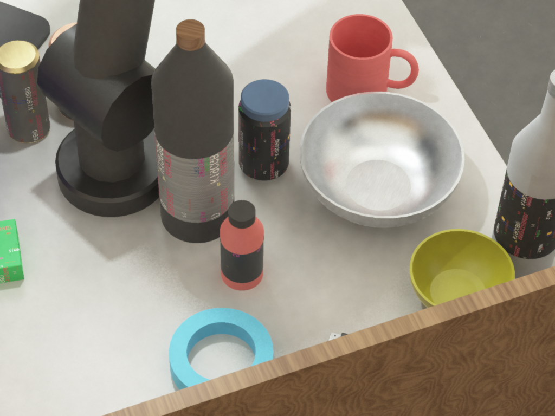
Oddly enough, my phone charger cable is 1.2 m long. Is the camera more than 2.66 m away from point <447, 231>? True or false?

false

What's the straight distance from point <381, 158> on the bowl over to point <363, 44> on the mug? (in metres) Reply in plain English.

approx 0.16 m

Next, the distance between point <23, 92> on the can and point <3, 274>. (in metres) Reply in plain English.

Just about 0.22 m.

